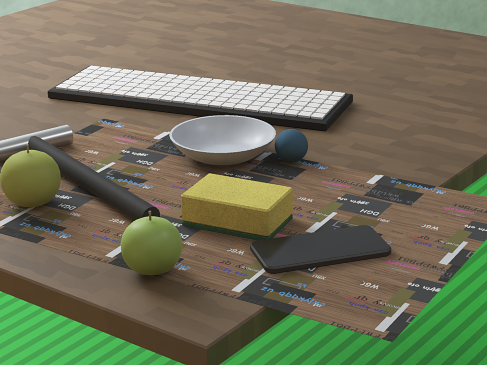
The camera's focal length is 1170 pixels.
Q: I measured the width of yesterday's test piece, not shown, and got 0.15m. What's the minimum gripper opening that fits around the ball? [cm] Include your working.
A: Depth ≈ 147.8 cm
Edge pixels: (275, 145), (307, 145)
Apparent span = 307 - 275 = 32 px
Actual span = depth * apparent span / focal length = 147.8 * 32 / 1170 = 4.0 cm
